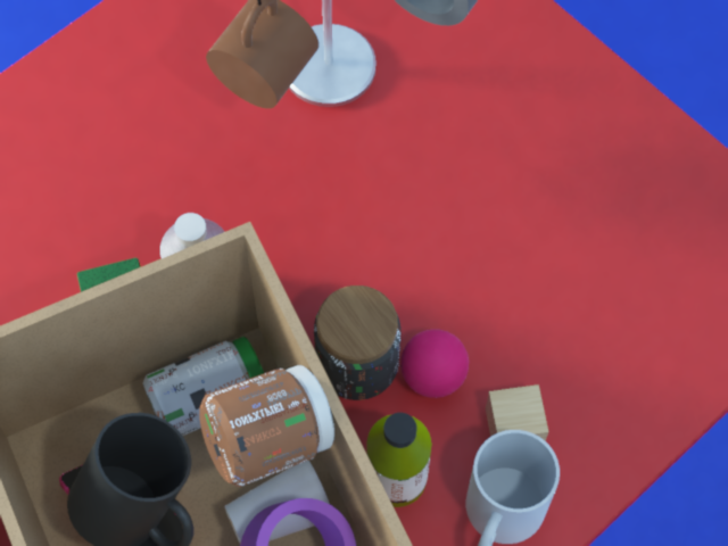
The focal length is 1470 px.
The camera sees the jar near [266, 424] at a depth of 1.25 m.
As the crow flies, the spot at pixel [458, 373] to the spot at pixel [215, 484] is 0.27 m.
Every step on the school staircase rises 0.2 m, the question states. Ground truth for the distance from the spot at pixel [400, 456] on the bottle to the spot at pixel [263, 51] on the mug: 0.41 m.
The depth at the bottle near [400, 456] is 1.34 m.
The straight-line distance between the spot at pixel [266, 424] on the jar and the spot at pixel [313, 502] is 0.14 m.
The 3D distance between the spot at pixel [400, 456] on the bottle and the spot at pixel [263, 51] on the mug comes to 0.41 m.
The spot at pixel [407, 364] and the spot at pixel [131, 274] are 0.3 m apart.
